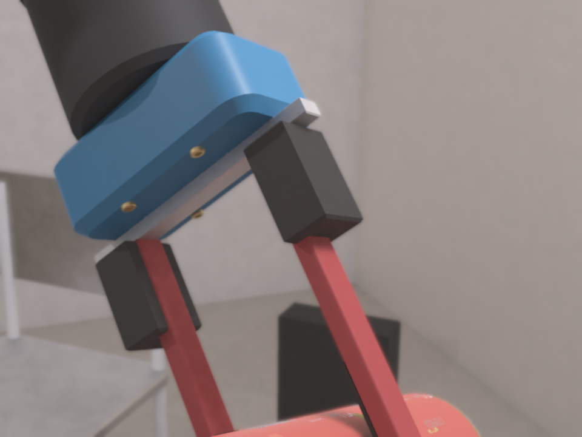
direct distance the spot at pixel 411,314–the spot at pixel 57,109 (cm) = 144
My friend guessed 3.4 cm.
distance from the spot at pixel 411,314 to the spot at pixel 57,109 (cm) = 144
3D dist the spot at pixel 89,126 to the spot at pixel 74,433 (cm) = 139.2
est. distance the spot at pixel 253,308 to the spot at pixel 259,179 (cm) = 309.7
